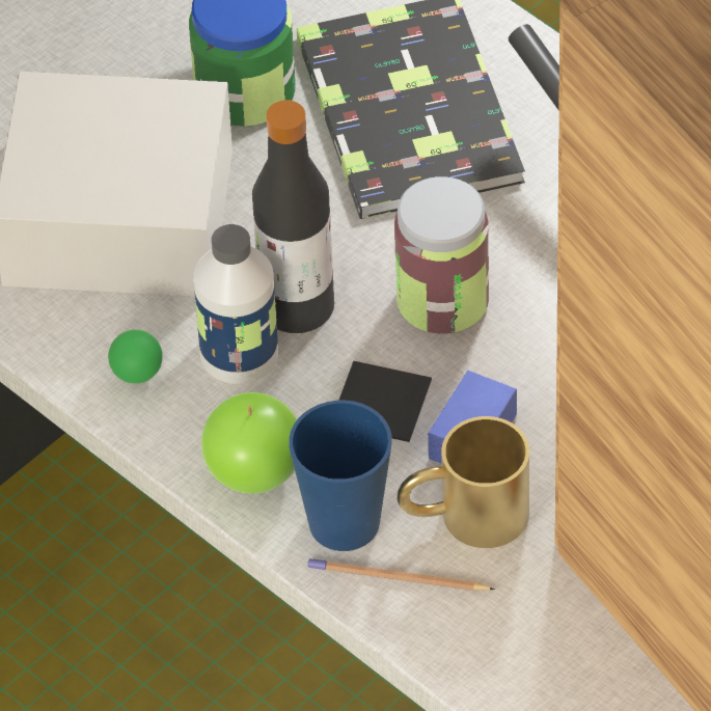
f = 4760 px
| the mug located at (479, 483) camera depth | 3.61 metres |
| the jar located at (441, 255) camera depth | 3.72 metres |
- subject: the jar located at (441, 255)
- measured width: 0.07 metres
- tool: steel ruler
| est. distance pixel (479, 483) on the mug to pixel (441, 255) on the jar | 0.2 metres |
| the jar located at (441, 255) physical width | 0.07 metres |
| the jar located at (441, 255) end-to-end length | 0.12 metres |
